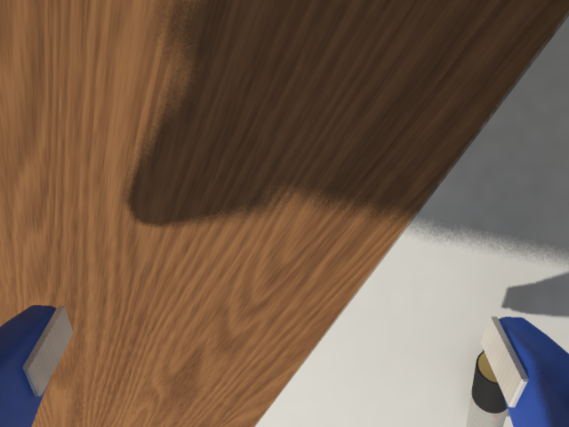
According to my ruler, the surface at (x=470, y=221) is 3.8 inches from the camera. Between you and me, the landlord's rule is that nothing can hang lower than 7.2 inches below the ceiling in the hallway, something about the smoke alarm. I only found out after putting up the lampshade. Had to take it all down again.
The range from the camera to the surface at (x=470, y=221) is 3.8 inches.
